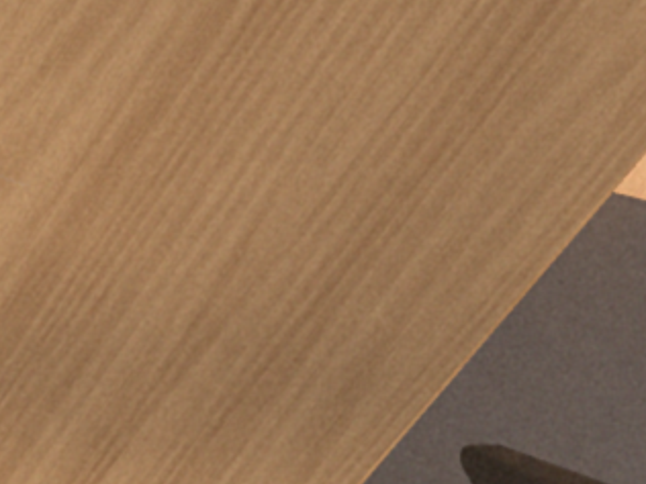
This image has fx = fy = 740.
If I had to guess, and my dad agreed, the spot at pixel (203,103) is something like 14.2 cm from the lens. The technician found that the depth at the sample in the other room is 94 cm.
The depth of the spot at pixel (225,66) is 16.3 cm.
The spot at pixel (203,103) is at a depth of 16.4 cm.
